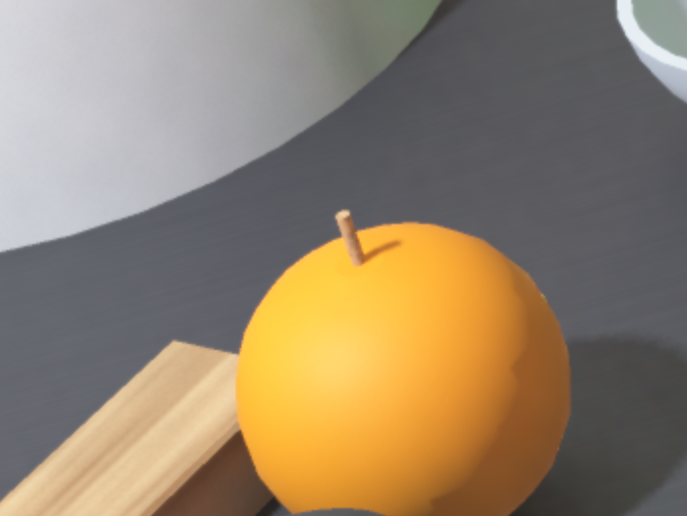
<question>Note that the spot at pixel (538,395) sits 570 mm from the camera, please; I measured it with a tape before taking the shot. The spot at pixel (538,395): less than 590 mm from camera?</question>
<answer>Yep.</answer>
